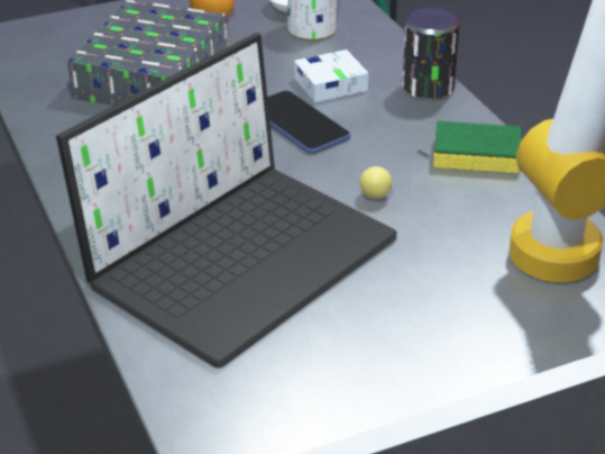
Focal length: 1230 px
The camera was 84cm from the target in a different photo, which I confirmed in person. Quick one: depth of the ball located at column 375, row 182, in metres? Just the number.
1.51
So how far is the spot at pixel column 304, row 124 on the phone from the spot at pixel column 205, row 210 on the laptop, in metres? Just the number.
0.24
